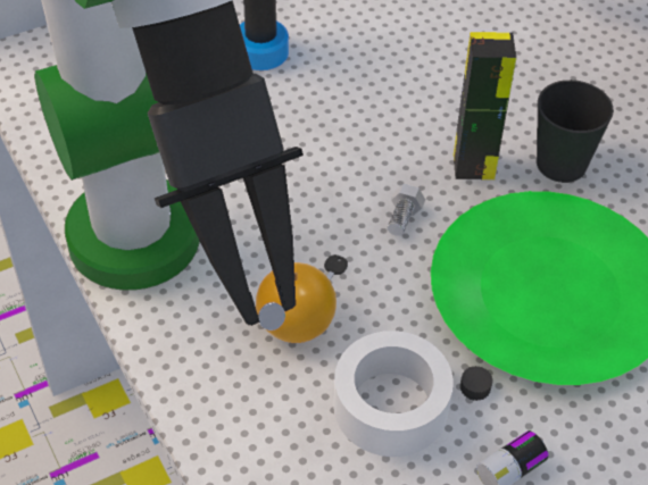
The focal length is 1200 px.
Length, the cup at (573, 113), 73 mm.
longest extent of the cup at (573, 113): 73 mm
